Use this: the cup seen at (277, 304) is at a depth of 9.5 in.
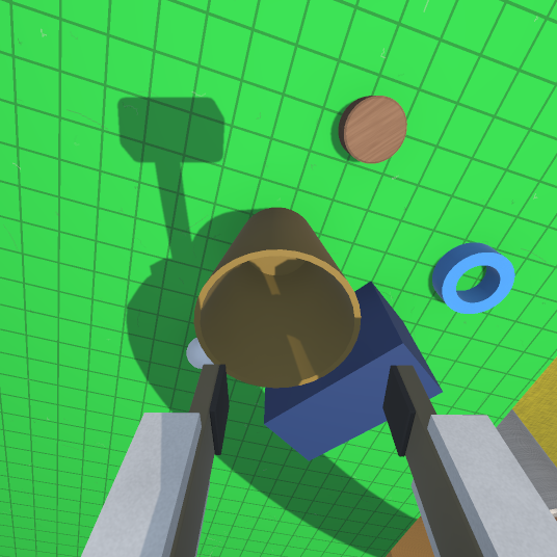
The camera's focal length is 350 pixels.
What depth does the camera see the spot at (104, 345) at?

12.1 in

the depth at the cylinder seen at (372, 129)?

8.1 in

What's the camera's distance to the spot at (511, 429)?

19.3 in

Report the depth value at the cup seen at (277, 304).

9.5 in

